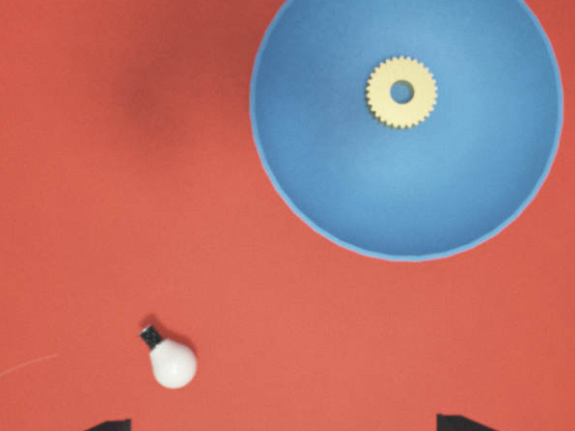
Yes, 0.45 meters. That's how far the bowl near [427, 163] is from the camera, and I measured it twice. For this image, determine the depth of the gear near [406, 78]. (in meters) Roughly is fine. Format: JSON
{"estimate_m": 0.44}
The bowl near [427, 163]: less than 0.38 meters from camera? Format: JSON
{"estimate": false}
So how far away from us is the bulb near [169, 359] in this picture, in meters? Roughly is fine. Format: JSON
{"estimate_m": 0.41}
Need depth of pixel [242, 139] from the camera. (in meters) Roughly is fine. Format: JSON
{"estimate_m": 0.45}
